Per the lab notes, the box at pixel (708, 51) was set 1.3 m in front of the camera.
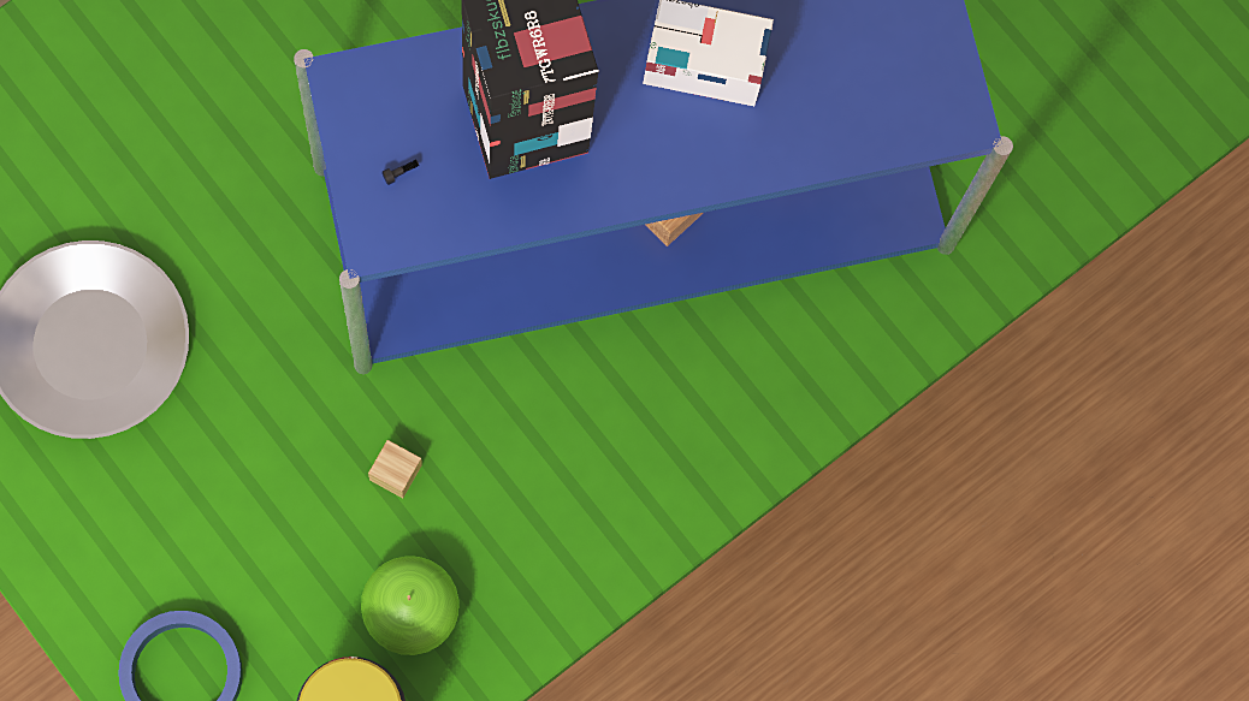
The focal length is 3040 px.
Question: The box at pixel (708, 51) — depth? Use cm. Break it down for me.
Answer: Depth = 130.0 cm, as given
So the depth is 130.0 cm.
